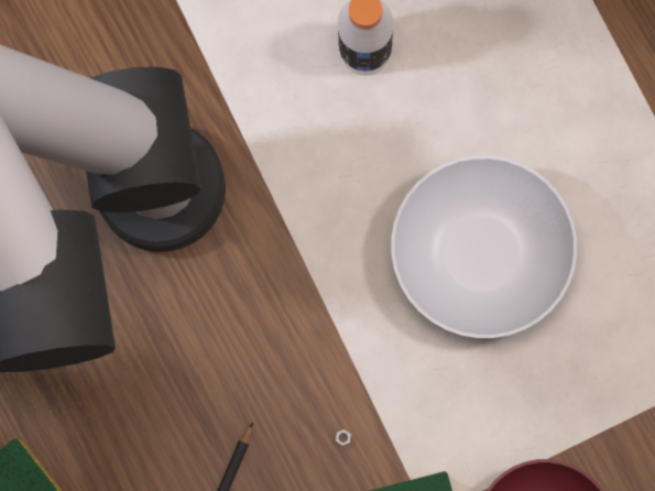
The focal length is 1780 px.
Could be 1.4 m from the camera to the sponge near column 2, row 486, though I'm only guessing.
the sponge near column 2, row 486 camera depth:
1.6 m
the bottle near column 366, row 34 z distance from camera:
1.6 m
